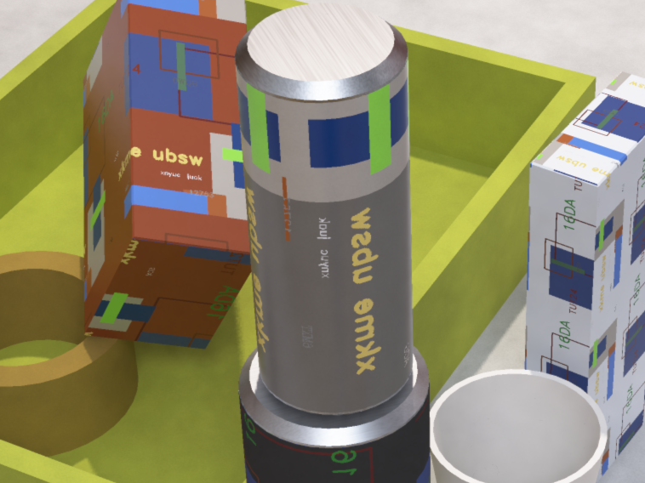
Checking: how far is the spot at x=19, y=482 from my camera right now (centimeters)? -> 90 centimeters
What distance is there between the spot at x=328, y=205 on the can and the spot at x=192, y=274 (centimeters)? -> 34 centimeters
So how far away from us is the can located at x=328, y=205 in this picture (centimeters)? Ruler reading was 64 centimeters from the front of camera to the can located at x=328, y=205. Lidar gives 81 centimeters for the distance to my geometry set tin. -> 64 centimeters
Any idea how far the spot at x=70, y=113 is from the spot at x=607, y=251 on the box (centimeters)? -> 43 centimeters
